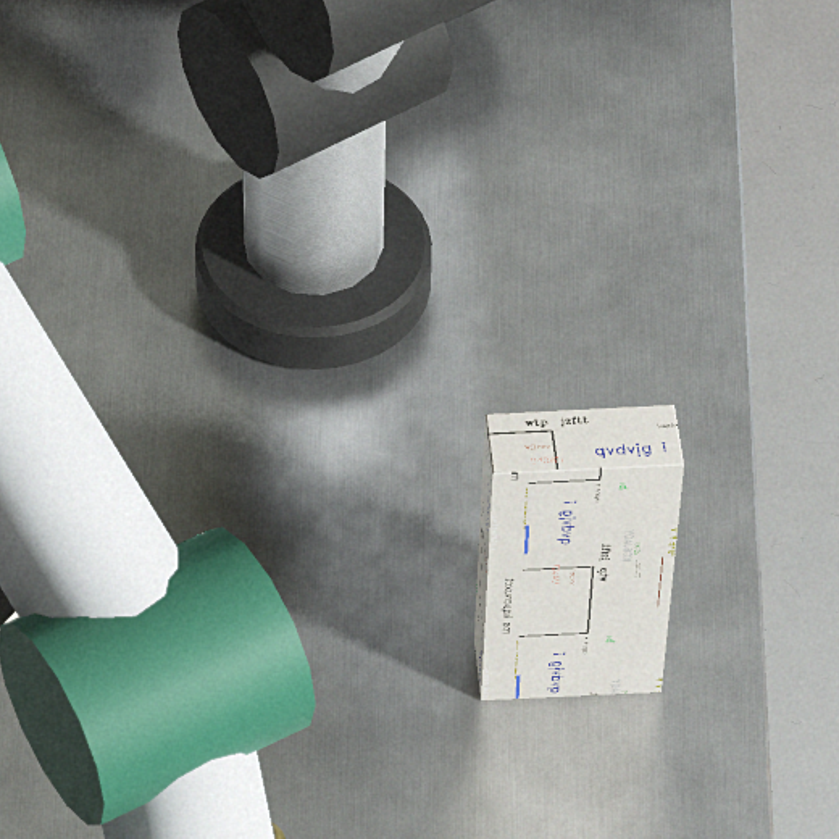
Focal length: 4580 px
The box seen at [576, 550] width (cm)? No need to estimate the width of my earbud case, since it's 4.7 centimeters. 10 centimeters
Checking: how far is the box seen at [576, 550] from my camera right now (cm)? 228 centimeters
